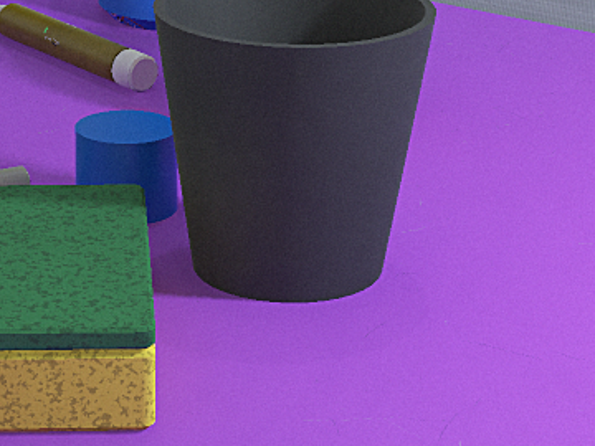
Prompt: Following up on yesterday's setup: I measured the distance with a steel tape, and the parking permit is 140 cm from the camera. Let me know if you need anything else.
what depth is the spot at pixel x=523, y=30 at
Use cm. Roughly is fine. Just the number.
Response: 88

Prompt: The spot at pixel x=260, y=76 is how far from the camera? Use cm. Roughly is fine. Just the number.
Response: 57

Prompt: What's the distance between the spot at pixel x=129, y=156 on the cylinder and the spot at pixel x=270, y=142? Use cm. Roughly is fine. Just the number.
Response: 8

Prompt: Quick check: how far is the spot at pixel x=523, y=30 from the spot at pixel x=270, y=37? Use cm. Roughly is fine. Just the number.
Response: 26

